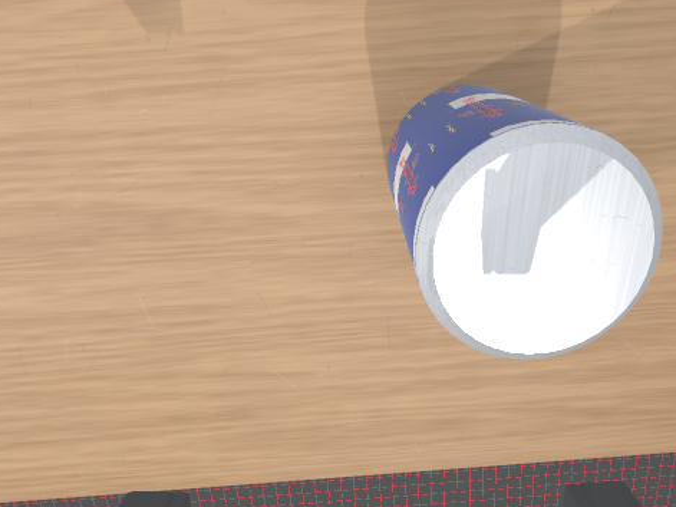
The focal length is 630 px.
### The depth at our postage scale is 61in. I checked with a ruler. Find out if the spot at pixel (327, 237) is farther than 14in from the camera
no

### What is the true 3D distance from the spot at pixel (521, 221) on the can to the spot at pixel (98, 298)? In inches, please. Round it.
around 8in

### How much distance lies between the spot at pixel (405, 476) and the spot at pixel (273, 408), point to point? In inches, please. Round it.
around 43in

